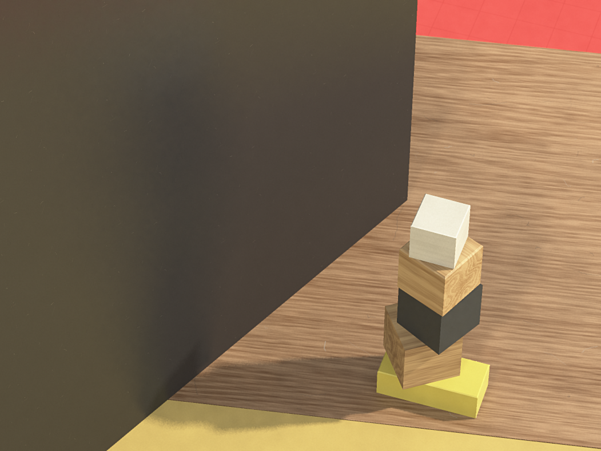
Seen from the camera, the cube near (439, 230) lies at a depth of 1.32 metres.
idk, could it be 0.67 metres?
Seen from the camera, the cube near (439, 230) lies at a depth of 1.32 metres.
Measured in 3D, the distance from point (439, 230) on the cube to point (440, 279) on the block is 0.03 metres.
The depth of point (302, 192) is 1.42 metres.
